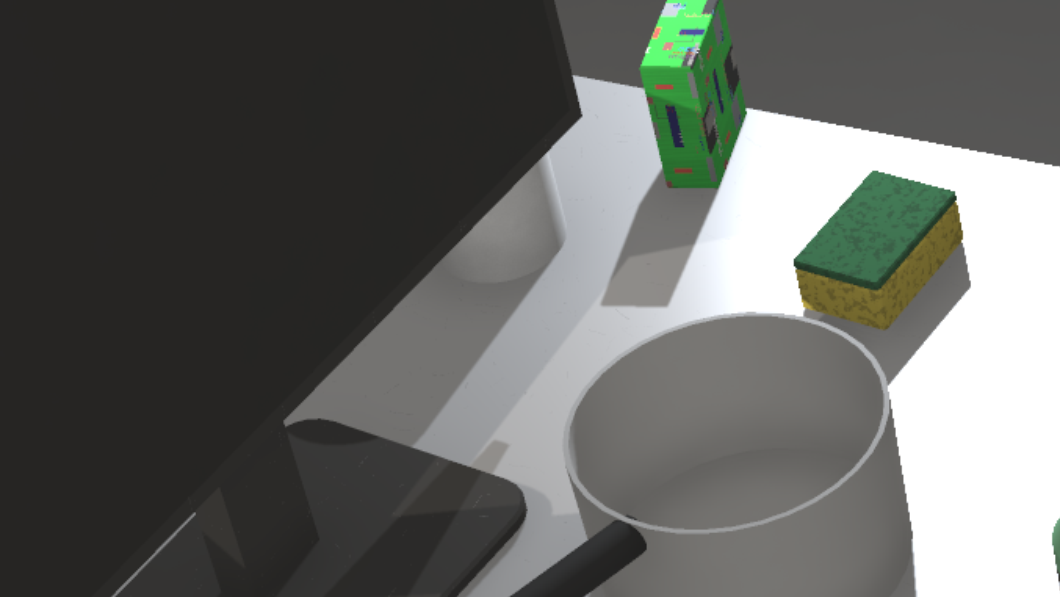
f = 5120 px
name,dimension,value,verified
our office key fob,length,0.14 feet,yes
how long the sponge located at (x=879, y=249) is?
0.3 feet
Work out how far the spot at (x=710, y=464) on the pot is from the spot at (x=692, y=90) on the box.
0.8 feet
